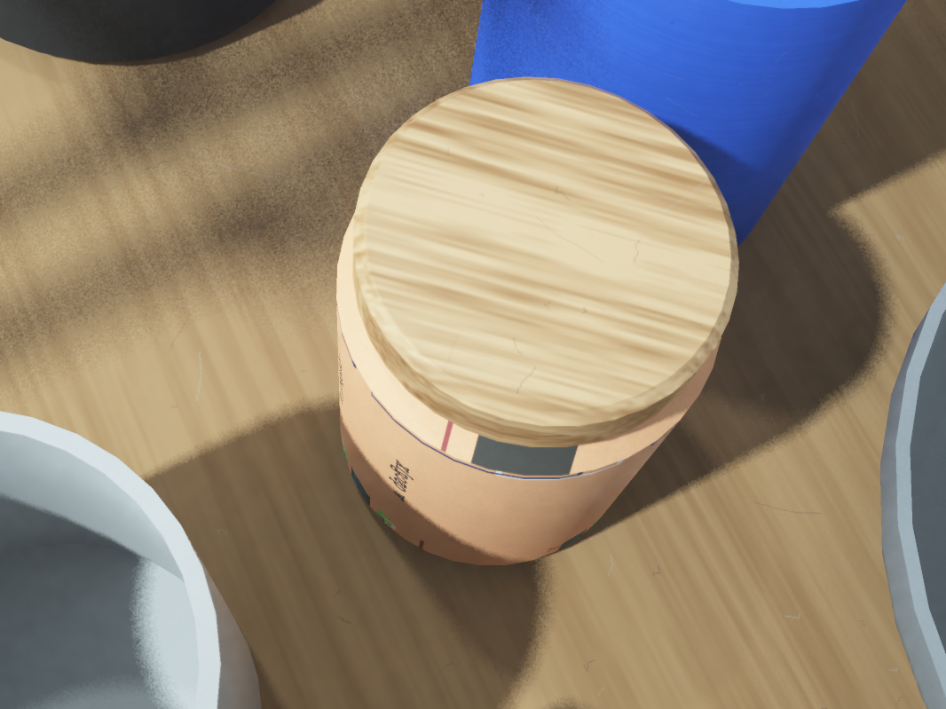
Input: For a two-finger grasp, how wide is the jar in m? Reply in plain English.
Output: About 0.067 m across.
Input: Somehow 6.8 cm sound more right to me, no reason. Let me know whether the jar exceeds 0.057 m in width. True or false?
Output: true
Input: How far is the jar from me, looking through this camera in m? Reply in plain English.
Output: I'd say 0.182 m.
